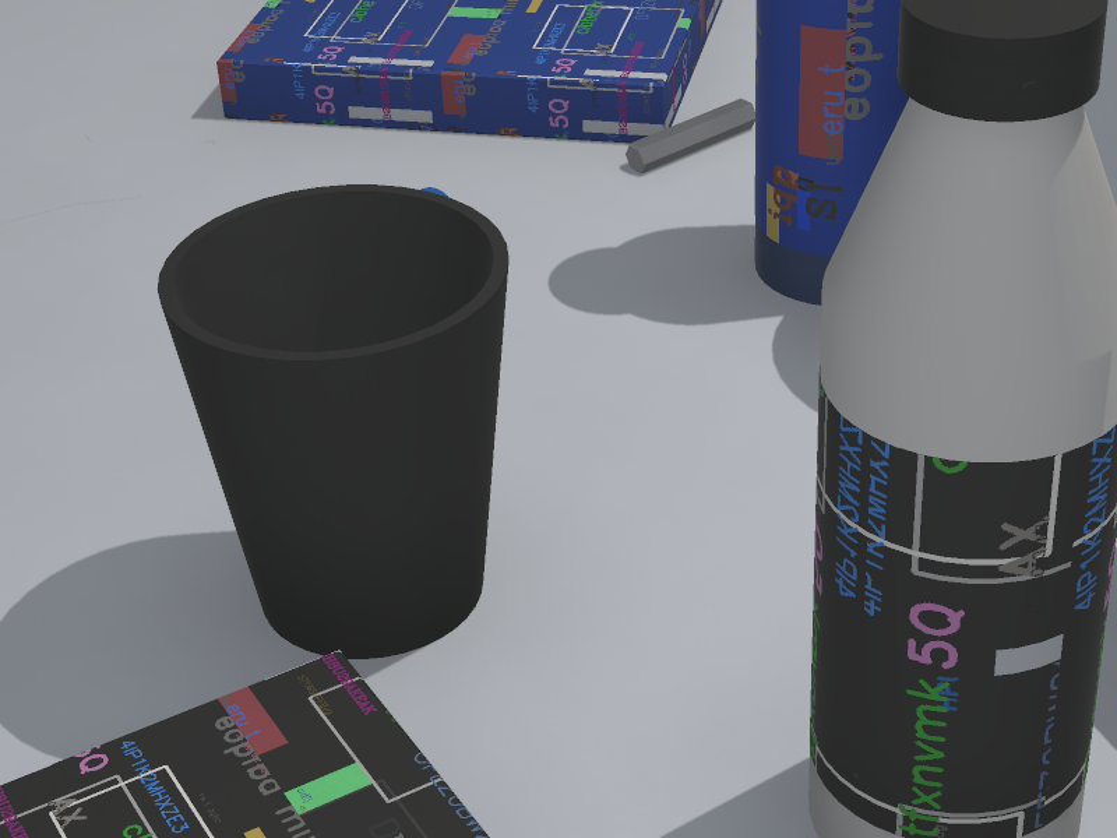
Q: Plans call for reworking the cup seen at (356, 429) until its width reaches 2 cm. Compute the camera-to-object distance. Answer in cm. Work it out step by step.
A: Physical size ≈ 6.0 cm
Edge pixels: (216, 465), (499, 370)
Size in pixels = sqrt((499 - 216)^2 + (465 - 370)^2) = 299 px
Focal length ≈ 2130 px
Distance from the camera = focal length * physical size / size in pixels = 2130 * 6.0 / 299 = 42.7 cm
